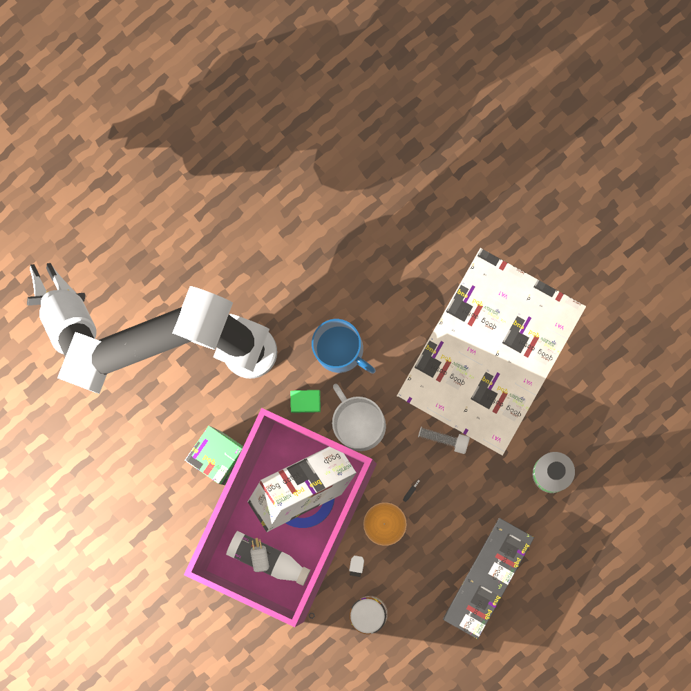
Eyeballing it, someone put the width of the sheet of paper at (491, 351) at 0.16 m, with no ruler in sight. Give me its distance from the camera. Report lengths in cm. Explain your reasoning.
Actual size ≈ 20.8 cm
Endpoints: (439, 321), (543, 380)
Apparent size = √((543 − 439)² + (380 − 321)²) = 120 px
Focal length ≈ 2140 px
Depth = focal length × actual size / apparent size = 2140 × 20.8 / 120 = 370.9 cm
